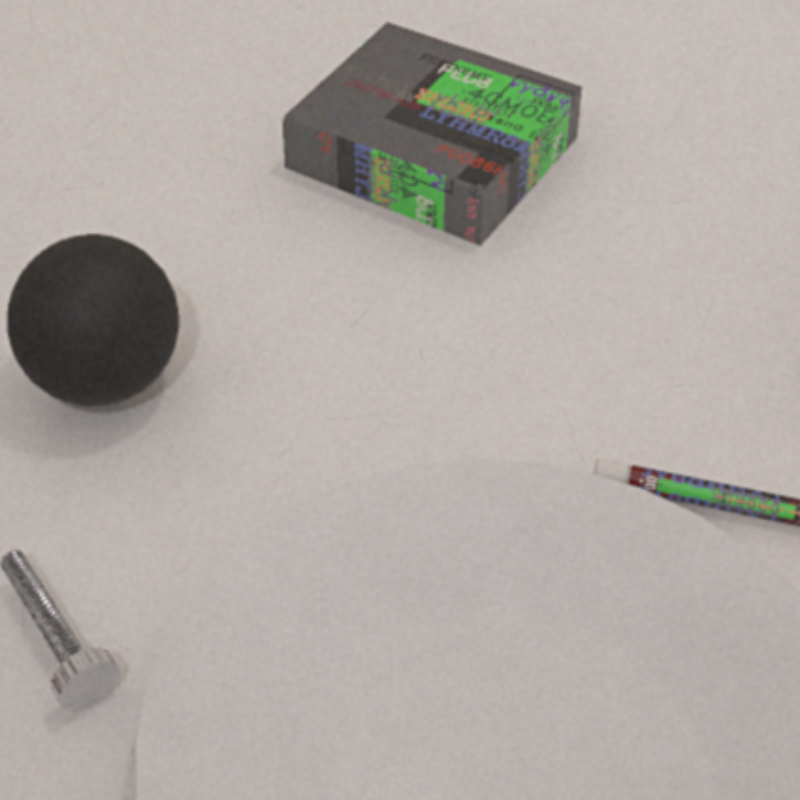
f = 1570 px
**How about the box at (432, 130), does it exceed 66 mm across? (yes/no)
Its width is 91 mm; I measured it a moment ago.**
Yes

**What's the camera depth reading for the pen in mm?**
463 mm

